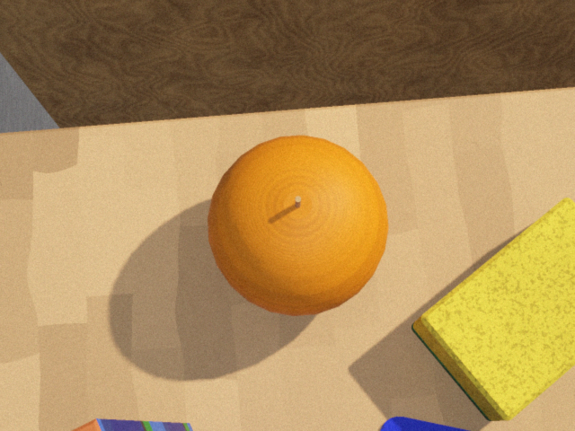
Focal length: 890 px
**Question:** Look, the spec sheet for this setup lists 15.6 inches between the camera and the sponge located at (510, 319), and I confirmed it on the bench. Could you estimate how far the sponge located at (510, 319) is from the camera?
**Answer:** 15.6 inches.

